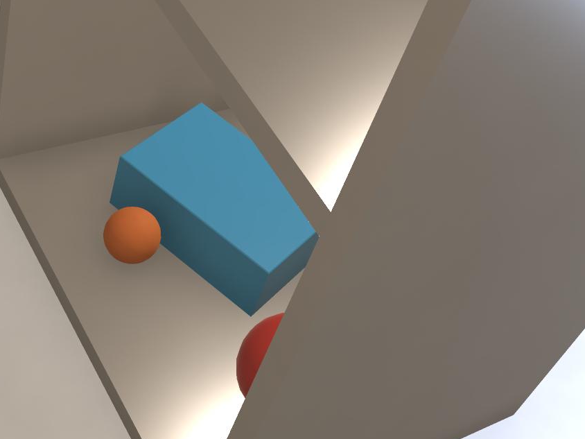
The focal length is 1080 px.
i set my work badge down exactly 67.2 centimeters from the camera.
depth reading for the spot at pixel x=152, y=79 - 86.6 centimeters
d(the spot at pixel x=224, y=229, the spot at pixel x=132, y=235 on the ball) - 6.7 centimeters
